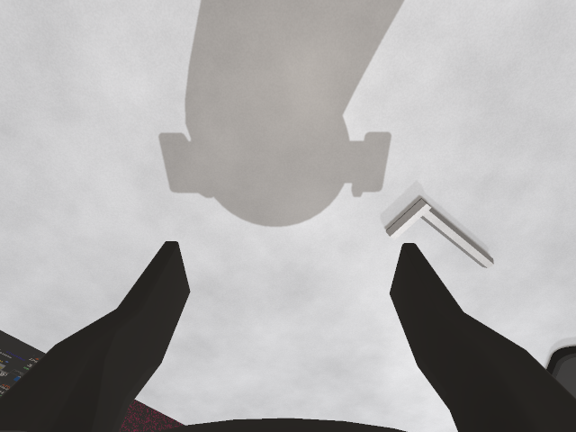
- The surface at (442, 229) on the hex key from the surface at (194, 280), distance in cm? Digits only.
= 15.1
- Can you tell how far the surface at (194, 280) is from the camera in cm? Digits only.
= 18.6
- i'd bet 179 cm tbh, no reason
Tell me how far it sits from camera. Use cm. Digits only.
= 18.6
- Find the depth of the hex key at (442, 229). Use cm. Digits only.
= 16.1
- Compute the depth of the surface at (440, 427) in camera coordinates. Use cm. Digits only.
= 28.2
